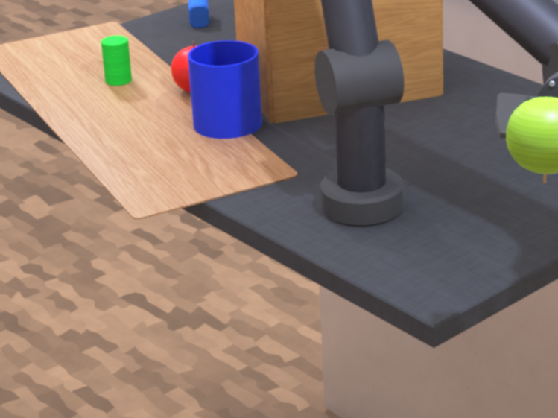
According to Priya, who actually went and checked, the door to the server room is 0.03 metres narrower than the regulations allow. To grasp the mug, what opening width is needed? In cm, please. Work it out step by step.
Distance from the camera ≈ 191.0 cm
Edge pixels: (191, 91), (259, 87)
Apparent size = √((259 - 191)² + (91 - 87)²) = 68 px
Focal length ≈ 1490 px
True size = distance from the camera × apparent size / focal length = 191.0 × 68 / 1490 = 8.7 cm
